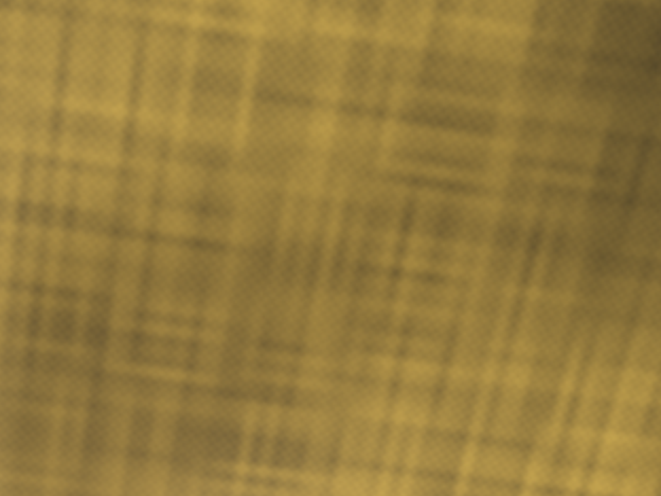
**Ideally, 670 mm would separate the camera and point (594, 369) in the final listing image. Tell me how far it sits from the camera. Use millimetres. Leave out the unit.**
134

